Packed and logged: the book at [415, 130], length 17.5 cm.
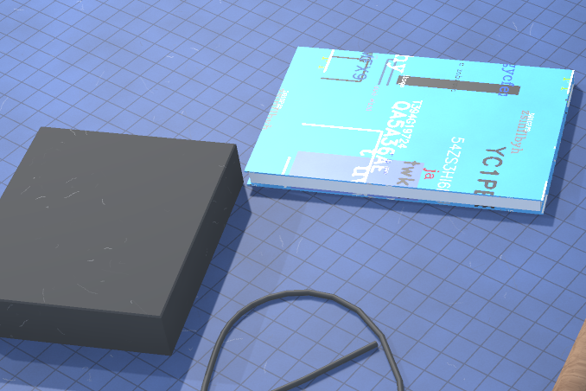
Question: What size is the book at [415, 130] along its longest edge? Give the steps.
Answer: True span = 17.5 cm (as stated)
No estimate is needed, so the answer is 17.5 cm.
